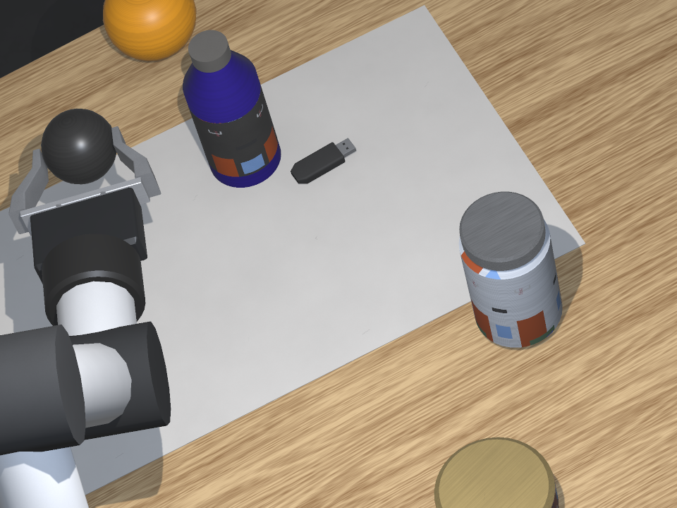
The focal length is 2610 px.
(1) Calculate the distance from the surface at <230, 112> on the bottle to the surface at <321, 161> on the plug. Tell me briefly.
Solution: About 0.1m apart.
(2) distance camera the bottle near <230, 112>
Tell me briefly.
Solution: Maybe 1.96m.
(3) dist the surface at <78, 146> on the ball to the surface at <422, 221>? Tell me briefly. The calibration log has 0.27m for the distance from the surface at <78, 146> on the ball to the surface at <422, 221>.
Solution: It's 0.27m.
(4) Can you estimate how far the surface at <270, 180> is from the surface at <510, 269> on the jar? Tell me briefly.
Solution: Straight line: 0.28m.
